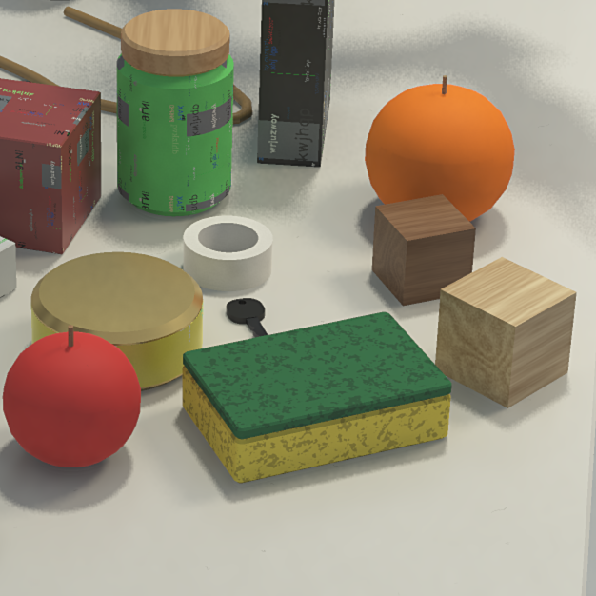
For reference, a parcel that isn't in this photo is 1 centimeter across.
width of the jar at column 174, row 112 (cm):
6
